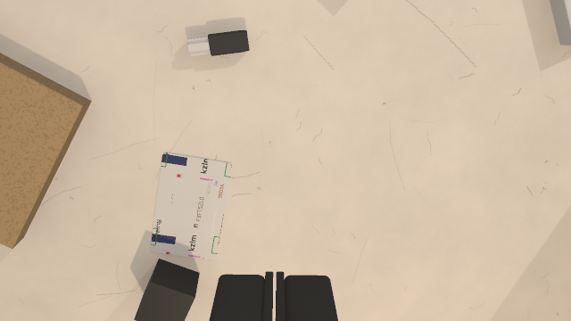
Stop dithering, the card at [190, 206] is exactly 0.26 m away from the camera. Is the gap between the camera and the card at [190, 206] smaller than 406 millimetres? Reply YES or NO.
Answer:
YES.
